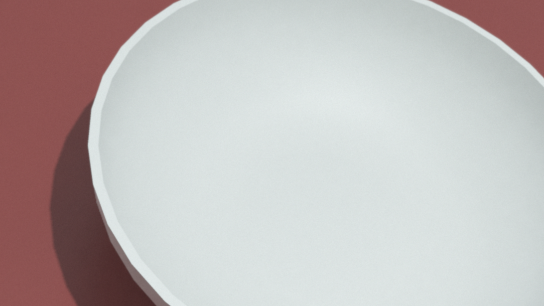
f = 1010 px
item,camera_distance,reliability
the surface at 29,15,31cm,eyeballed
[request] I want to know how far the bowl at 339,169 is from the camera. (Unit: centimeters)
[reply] 36.7
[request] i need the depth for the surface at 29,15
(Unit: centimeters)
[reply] 39.3
